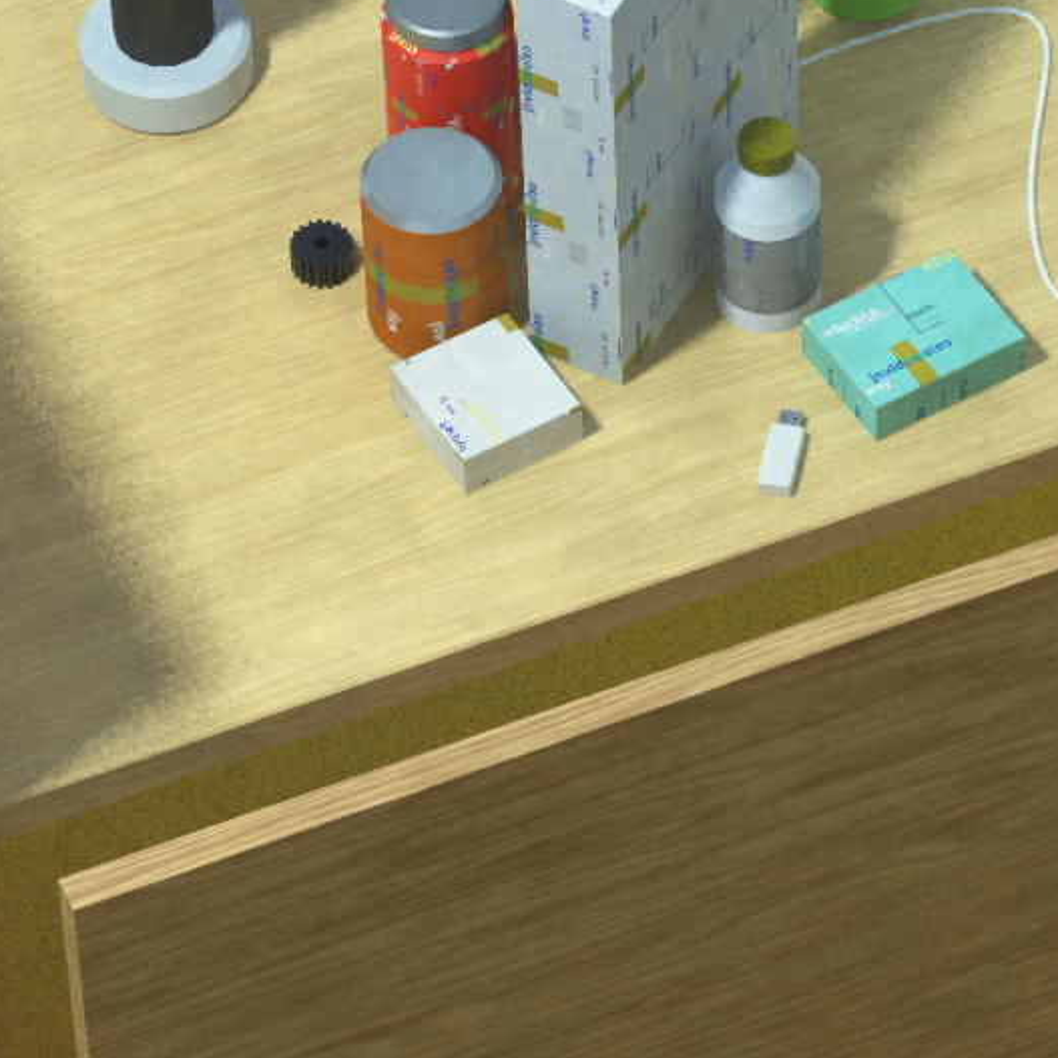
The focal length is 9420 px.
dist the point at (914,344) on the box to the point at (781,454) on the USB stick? Estimated: 0.3 feet.
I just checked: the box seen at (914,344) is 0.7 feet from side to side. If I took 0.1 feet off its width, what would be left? It works out to 0.6 feet.
